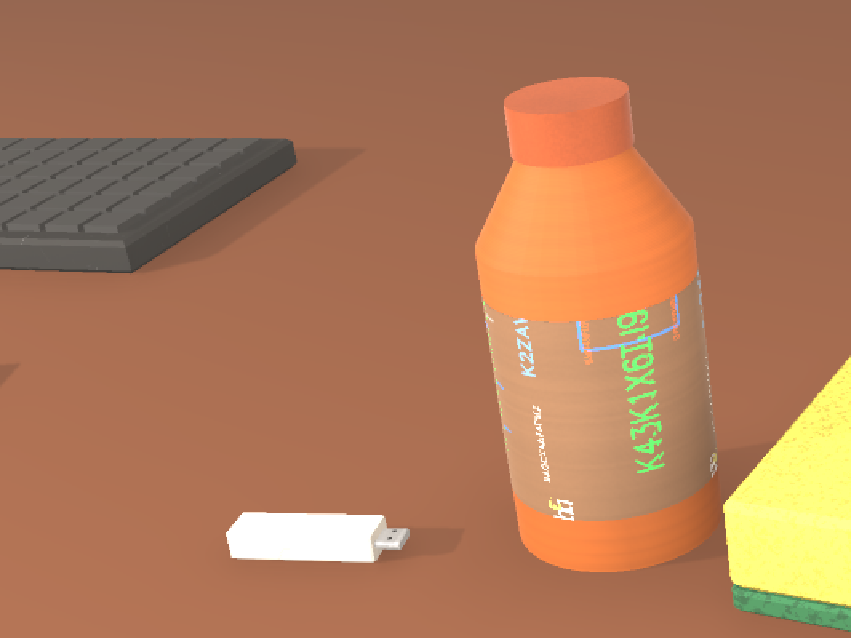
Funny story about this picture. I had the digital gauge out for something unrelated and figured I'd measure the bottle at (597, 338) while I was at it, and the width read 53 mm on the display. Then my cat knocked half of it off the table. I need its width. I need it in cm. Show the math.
Actual size ≈ 5.3 cm (as stated)
Answer: 5.3 cm
